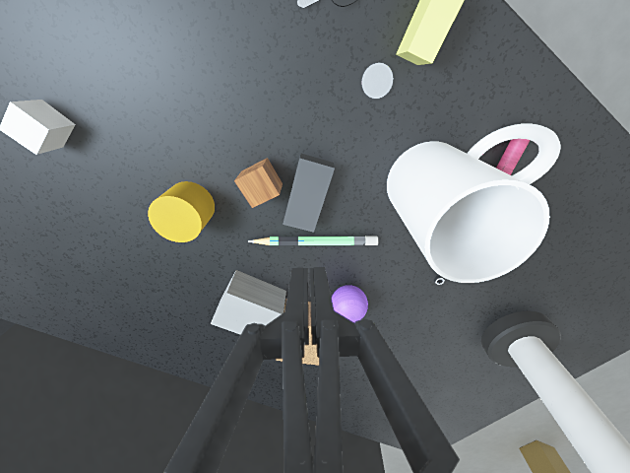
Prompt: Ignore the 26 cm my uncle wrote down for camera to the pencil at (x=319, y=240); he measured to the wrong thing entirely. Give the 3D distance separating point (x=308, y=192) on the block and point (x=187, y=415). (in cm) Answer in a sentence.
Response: Going straight from point (x=308, y=192) on the block to point (x=187, y=415) covers 51.9 cm.

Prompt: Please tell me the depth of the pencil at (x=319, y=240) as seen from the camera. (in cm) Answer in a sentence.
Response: Along the camera's viewing axis, the pencil at (x=319, y=240) is 28.4 cm out.

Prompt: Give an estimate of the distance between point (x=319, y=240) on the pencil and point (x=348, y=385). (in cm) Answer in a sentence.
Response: A straight line from point (x=319, y=240) on the pencil to point (x=348, y=385) would be 28.1 cm long.

